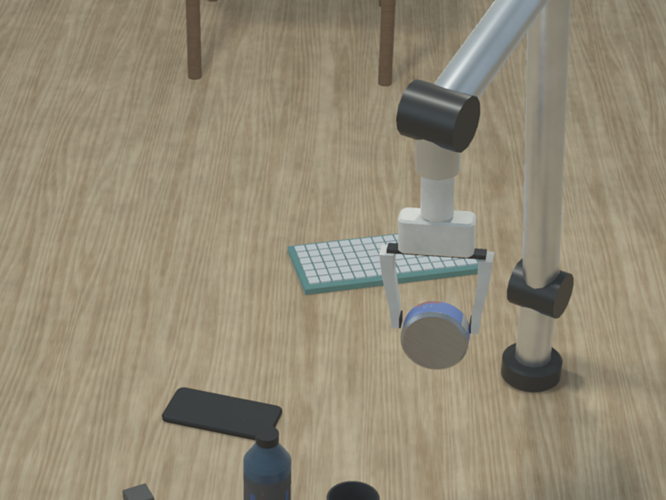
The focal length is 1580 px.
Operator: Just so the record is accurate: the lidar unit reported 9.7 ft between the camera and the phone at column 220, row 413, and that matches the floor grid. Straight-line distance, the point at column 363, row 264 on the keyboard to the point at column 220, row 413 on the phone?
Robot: Roughly 1.9 ft
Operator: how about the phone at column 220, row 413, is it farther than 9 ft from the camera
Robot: Yes
